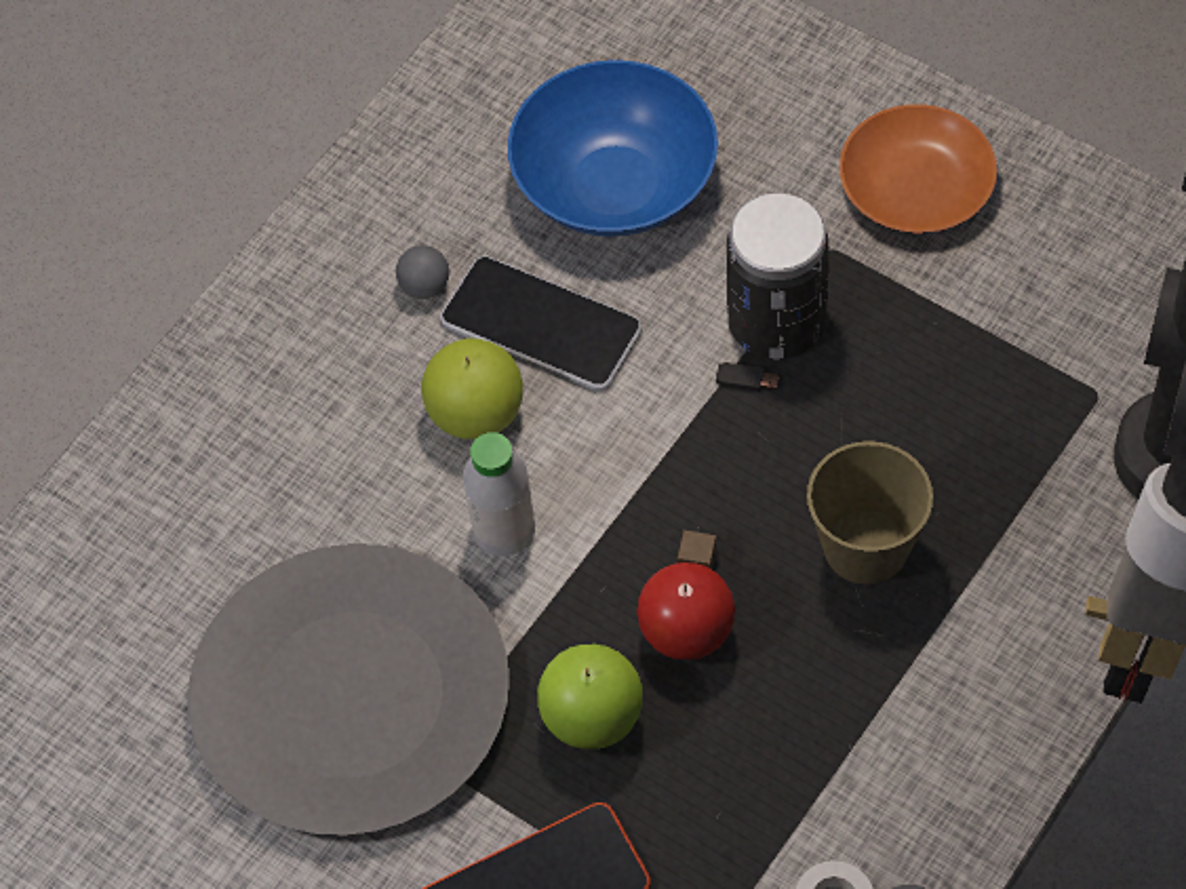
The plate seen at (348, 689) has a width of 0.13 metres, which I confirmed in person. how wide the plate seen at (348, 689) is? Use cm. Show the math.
Actual size = 13.0 cm, as given
There's nothing to calculate: the width is 13.0 cm.
